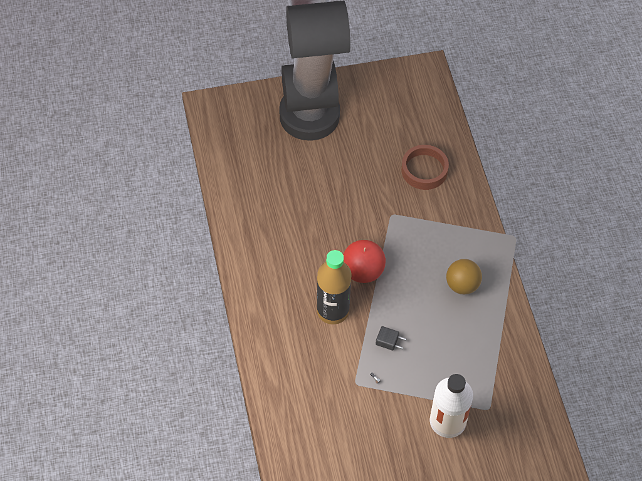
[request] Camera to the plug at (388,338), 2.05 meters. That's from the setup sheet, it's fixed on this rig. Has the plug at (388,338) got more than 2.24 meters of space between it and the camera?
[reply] No
